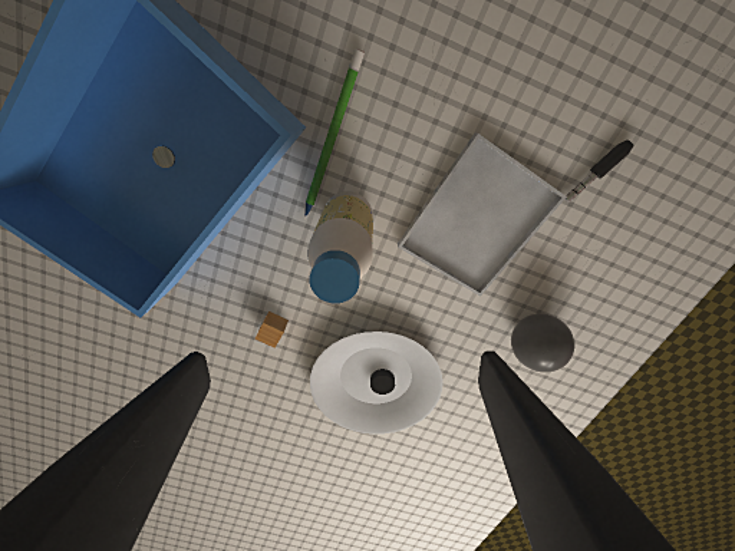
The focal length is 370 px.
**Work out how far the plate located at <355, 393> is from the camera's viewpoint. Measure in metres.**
0.43 m

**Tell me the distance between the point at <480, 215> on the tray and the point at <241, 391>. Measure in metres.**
0.328 m

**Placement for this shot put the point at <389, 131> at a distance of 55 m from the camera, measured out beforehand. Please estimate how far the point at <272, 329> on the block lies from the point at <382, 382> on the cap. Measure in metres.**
0.133 m

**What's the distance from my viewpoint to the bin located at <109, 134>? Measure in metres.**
0.31 m

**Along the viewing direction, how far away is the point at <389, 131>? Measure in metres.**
I think there's been a mix-up: it looks like 0.309 m, not 55 m.

